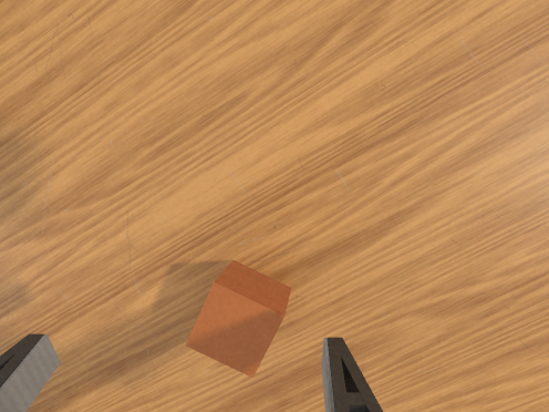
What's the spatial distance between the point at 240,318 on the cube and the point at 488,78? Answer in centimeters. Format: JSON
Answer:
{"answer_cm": 12.3}
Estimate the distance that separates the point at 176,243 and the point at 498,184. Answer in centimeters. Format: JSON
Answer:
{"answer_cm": 13}
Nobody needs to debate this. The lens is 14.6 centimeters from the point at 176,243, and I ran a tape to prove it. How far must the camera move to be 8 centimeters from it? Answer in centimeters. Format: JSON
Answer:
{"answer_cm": 6.6}
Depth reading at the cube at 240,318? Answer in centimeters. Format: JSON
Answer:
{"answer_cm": 11.7}
